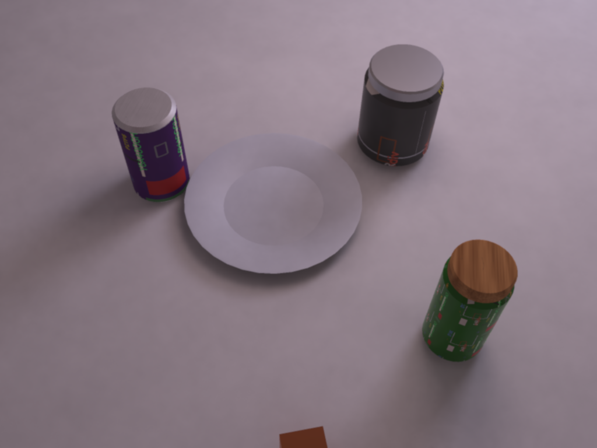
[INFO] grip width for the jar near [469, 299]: 0.06 m
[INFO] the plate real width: 0.2 m
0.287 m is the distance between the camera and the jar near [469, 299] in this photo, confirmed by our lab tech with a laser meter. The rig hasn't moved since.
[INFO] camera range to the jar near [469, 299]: 0.287 m
